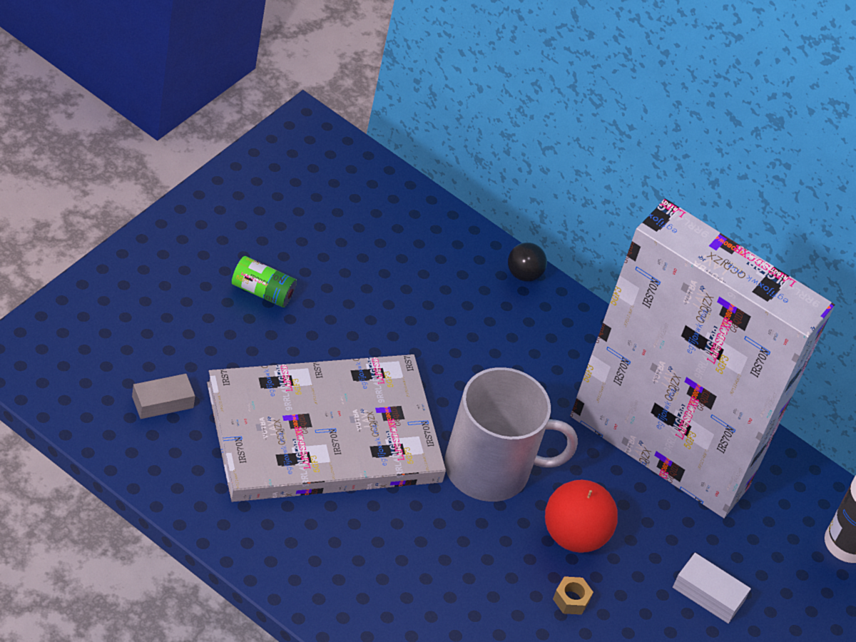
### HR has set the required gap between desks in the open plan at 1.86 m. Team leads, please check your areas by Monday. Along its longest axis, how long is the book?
0.22 m, roughly.

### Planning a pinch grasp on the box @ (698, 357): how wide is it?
My estimate is 0.2 m.

